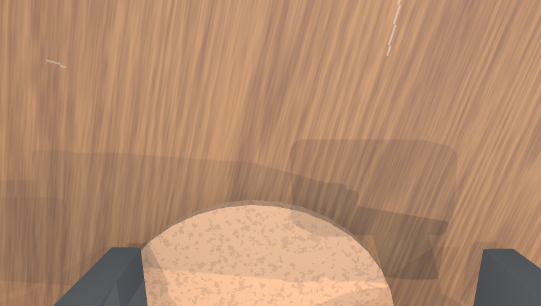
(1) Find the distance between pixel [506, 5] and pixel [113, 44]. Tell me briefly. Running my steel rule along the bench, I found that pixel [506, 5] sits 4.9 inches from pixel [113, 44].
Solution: 4.9 inches, going by the figure you gave.
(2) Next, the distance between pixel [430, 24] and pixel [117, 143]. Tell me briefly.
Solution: Straight line: 4.4 inches.
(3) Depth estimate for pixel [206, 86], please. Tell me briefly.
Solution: 4.4 inches from the camera.
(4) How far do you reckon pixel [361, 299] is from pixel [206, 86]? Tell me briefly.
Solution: 3.9 inches
